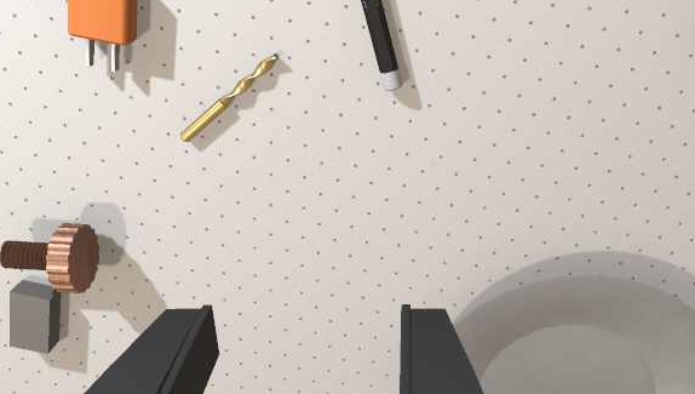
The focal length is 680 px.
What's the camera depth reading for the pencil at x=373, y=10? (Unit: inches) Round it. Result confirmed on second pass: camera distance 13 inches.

It's 13 inches.

